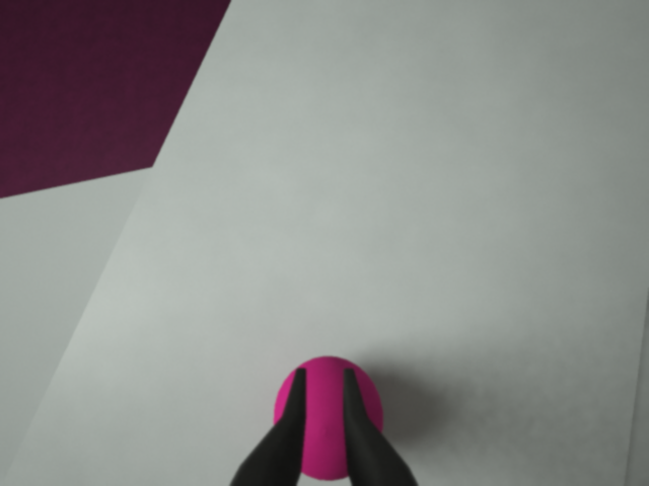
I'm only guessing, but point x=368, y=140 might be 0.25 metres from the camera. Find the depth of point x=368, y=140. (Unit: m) around 0.234 metres
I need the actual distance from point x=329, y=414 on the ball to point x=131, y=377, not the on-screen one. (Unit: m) around 0.147 metres
